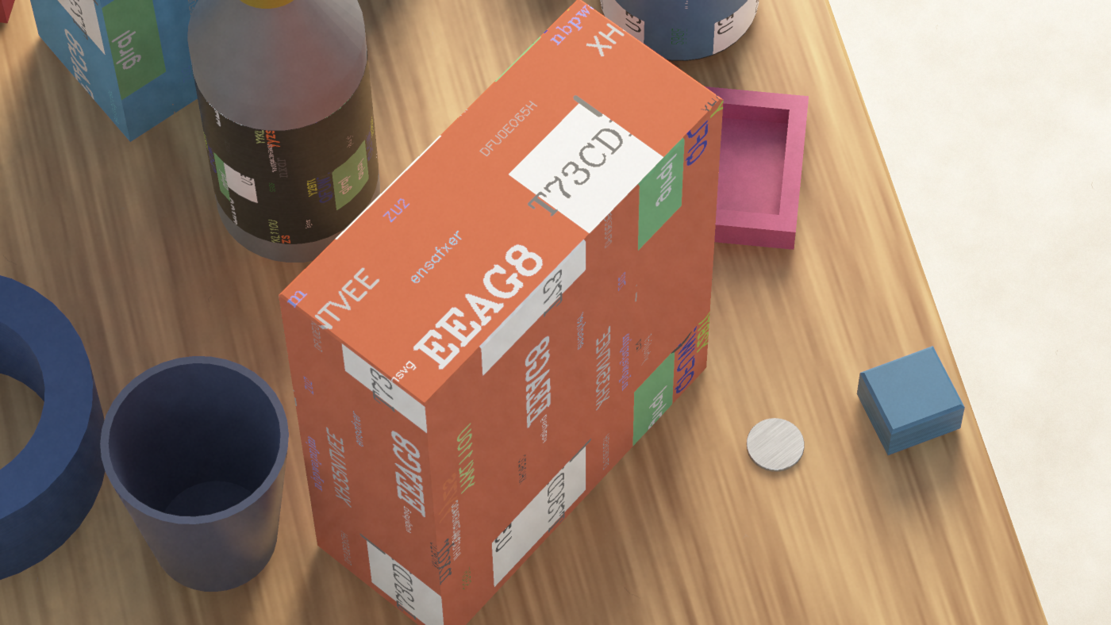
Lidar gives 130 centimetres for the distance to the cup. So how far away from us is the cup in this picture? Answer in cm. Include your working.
Distance from the camera ≈ 130.0 cm, as given
There's nothing to calculate: the depth is 130.0 cm.
